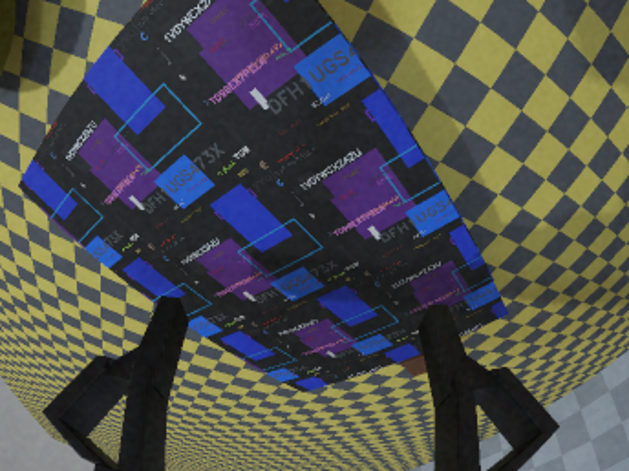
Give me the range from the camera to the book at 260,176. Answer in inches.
Close to 5.2 inches.
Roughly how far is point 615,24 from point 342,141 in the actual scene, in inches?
Somewhere around 6.1 inches.
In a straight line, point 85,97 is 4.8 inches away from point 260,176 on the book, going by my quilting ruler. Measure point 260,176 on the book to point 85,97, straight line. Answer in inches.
4.8 inches
